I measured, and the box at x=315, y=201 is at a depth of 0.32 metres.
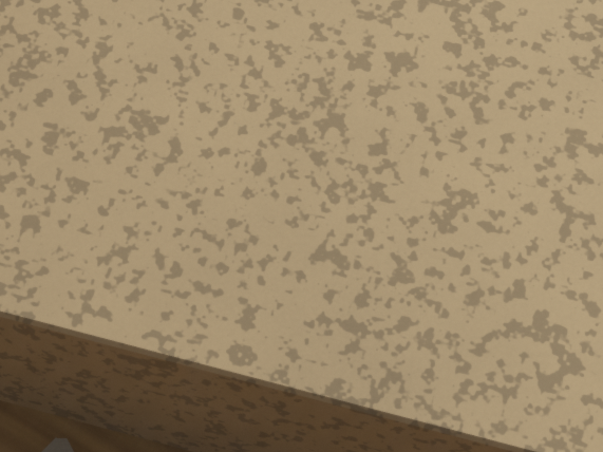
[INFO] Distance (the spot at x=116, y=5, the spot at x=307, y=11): 0.03 metres
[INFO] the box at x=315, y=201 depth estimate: 0.32 metres
